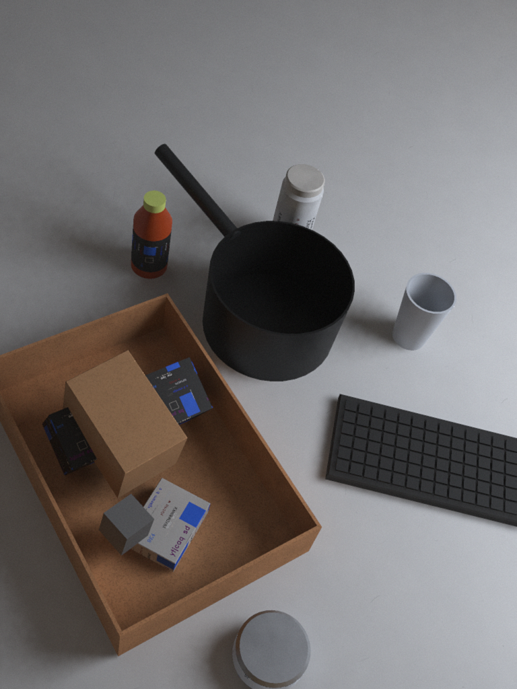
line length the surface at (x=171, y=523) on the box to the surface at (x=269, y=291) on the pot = 0.41 metres
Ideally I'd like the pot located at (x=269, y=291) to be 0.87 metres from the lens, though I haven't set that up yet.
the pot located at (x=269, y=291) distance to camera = 1.29 metres
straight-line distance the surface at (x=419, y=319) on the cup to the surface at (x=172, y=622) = 0.53 metres
